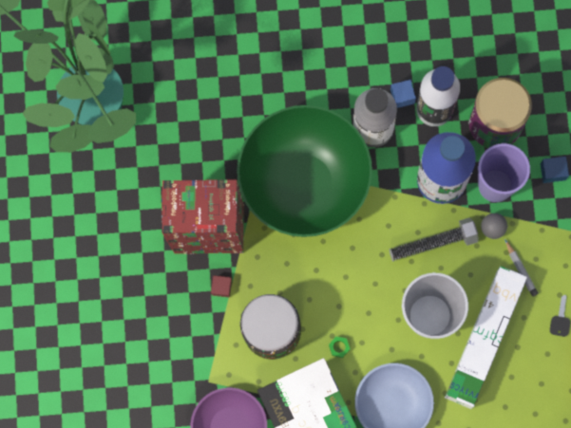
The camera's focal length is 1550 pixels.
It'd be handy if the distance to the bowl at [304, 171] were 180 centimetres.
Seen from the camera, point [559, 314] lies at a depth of 209 centimetres.
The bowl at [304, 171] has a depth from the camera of 214 centimetres.
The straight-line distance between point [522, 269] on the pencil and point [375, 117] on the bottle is 30 centimetres.
